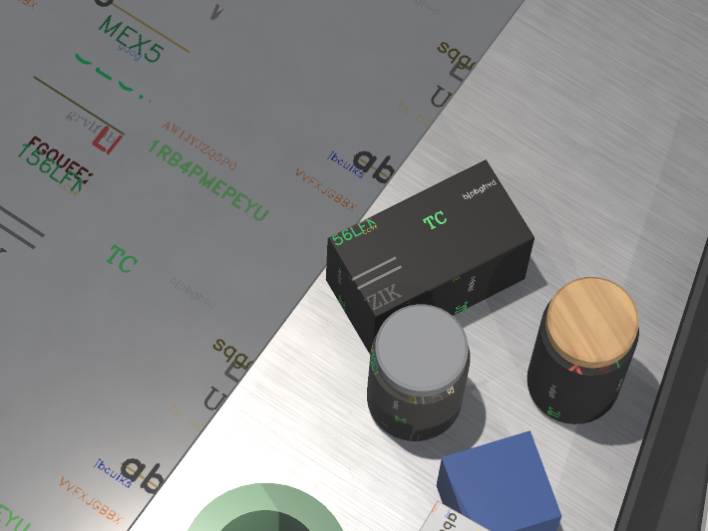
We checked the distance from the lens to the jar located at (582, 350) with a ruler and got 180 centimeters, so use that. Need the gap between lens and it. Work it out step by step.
Depth = 180.0 cm (given)
So the depth is 180.0 cm.
